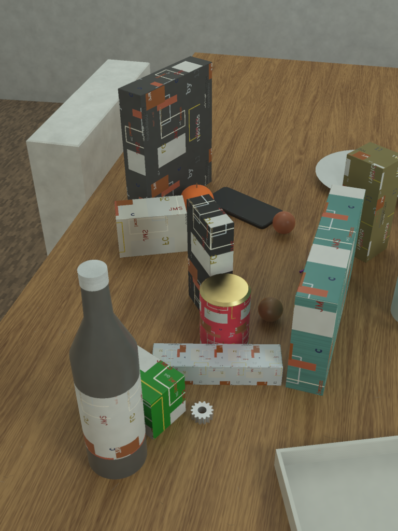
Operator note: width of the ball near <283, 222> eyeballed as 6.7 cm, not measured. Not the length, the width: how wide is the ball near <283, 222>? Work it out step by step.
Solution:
Distance ≈ 120.0 cm
Edge pixels: (272, 222), (295, 222)
Apparent span = 295 − 272 = 23 px
Focal length ≈ 650 px
Real span = distance × apparent span / focal length = 120.0 × 23 / 650 = 4.2 cm
